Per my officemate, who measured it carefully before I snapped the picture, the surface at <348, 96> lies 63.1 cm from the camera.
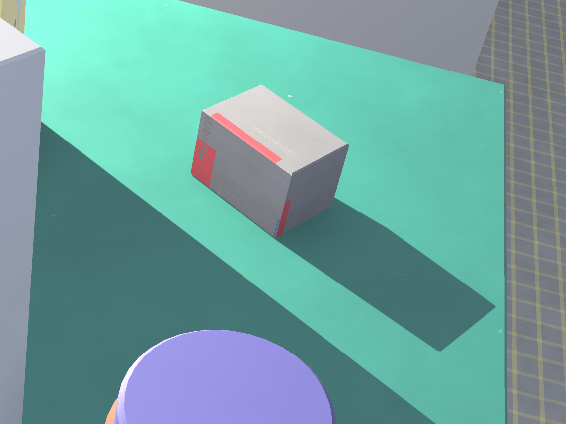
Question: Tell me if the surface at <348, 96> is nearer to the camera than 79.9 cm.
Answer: yes

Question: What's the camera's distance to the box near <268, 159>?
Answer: Seen from the camera, the box near <268, 159> lies at a depth of 50.1 cm.

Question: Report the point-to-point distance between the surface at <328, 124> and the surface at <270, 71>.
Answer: The Euclidean distance from the surface at <328, 124> to the surface at <270, 71> measures 5.7 cm.

